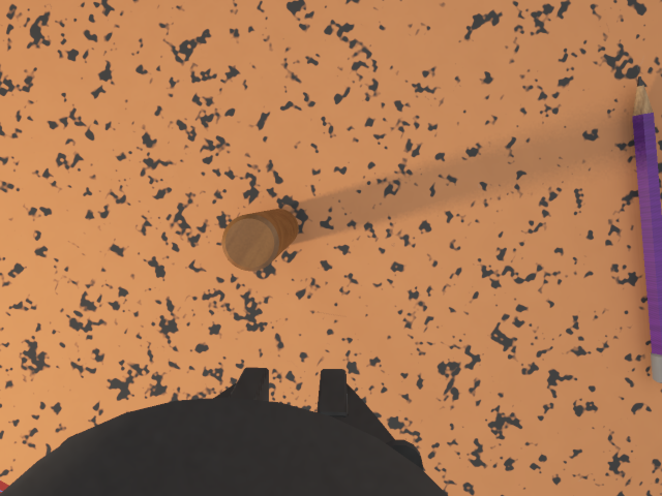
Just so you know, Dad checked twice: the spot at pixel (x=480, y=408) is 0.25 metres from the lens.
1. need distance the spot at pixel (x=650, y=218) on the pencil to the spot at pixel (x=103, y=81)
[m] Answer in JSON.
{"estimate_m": 0.261}
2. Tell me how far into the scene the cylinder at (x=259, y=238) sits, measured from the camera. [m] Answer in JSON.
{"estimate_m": 0.162}
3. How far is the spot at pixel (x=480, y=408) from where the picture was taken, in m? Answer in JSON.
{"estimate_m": 0.25}
